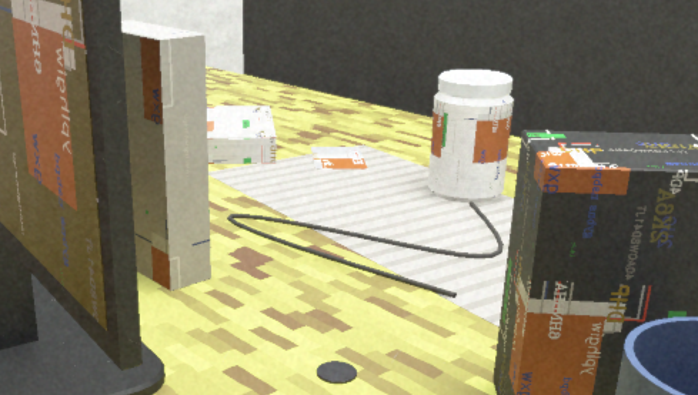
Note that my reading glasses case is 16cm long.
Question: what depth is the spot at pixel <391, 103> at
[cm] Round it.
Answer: 130cm.

